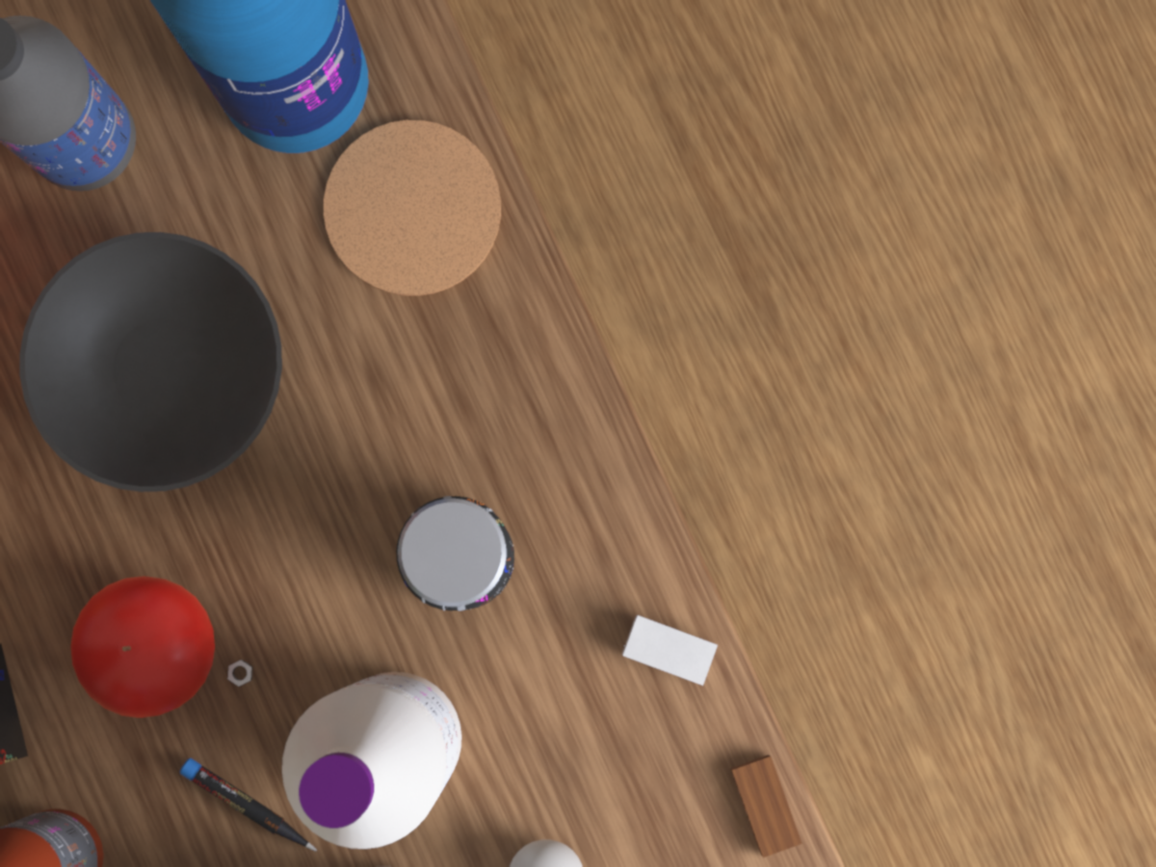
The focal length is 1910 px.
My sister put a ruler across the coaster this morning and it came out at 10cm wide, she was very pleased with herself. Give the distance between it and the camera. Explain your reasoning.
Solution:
Real span ≈ 10.0 cm, as given
Opposite edges: (324, 208), (500, 208)
Apparent span = 500 - 324 = 176 px
Distance = focal length · real span / apparent span = 1910 · 10.0 / 176 = 108.5 cm
